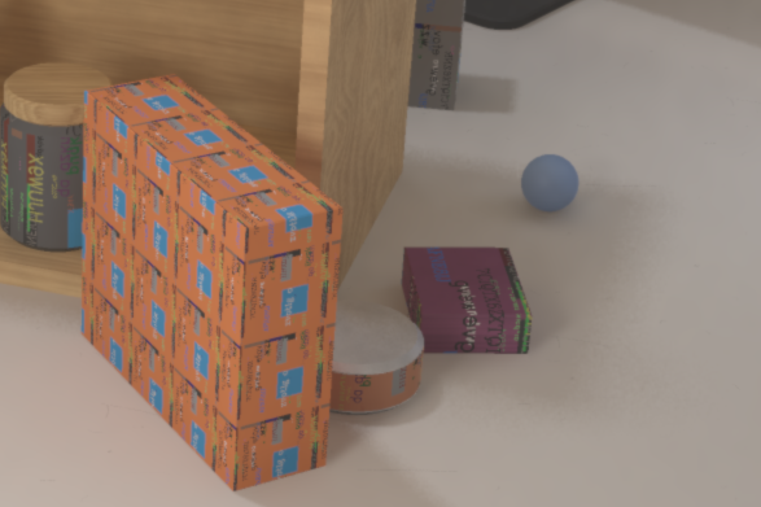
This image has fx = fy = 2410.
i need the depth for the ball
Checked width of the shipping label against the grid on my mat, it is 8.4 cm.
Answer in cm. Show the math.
Real size ≈ 3.9 cm
Edges: (521, 182), (578, 182)
Size in pixels = 578 - 521 = 57 px
Distance = focal length * real size / size in pixels = 2410 * 3.9 / 57 = 164.9 cm
